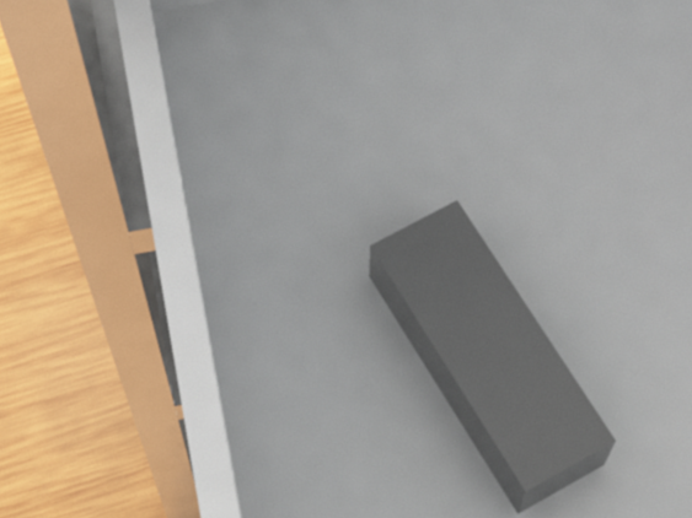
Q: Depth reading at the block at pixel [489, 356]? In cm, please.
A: About 47.9 cm.
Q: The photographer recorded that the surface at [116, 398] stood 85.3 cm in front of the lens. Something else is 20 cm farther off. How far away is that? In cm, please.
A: 105.3 cm.
